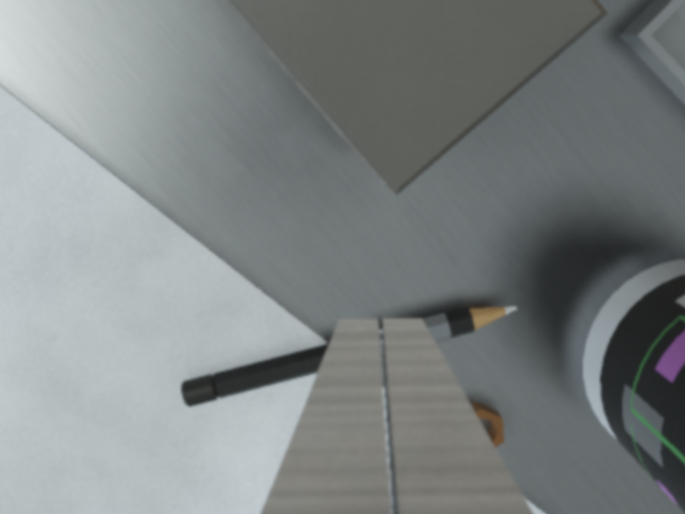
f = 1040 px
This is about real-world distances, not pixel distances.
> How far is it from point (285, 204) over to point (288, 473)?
about 19.8 cm
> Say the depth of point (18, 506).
about 30.7 cm
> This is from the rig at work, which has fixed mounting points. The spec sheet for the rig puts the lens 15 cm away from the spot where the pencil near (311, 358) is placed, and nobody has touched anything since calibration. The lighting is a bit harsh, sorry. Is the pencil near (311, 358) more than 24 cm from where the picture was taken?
no
